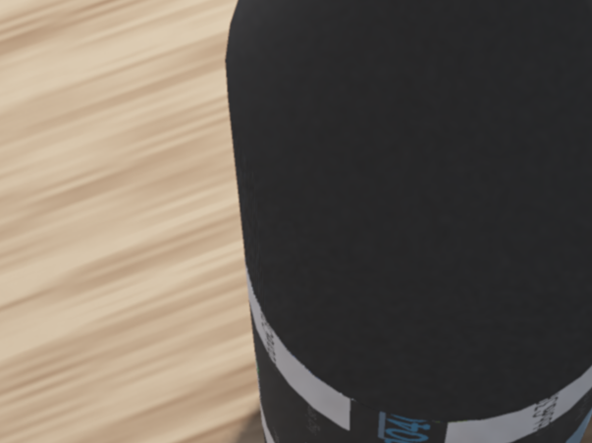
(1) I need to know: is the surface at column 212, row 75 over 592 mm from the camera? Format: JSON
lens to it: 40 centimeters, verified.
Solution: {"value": false}
